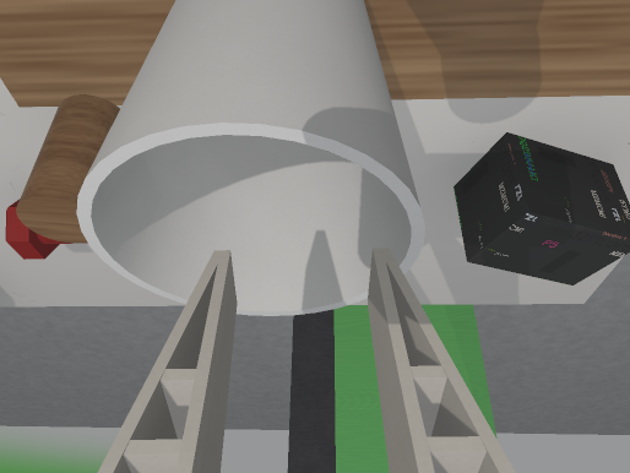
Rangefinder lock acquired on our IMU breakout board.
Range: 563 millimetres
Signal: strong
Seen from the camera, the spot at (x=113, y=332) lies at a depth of 2699 millimetres.
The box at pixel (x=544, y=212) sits 220 millimetres from the camera.
